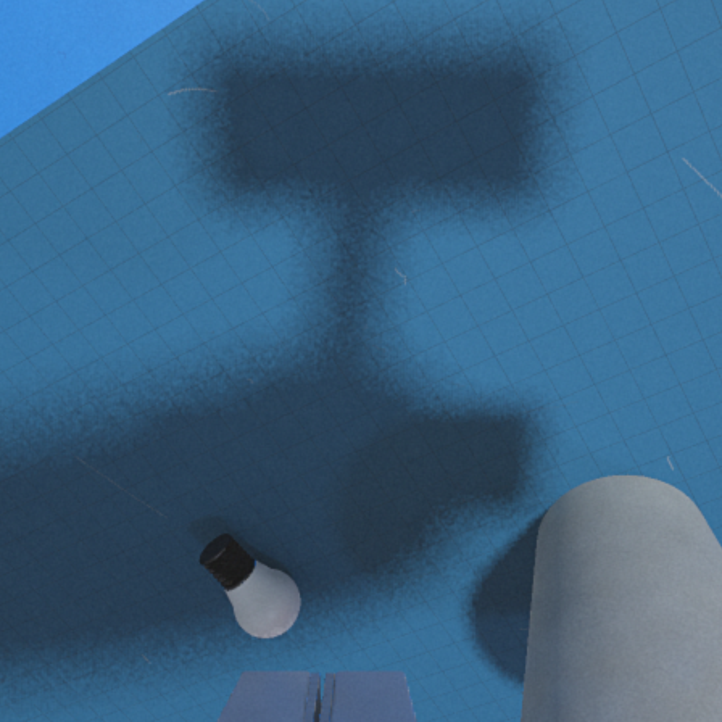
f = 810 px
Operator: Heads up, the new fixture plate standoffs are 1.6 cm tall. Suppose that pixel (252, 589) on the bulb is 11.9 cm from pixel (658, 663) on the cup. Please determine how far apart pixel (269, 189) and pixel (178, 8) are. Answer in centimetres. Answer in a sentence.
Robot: Measured point to point, pixel (269, 189) and pixel (178, 8) are 4.3 cm apart.
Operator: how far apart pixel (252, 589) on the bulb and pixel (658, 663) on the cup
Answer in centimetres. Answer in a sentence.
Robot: Pixel (252, 589) on the bulb and pixel (658, 663) on the cup are 11.9 cm apart.
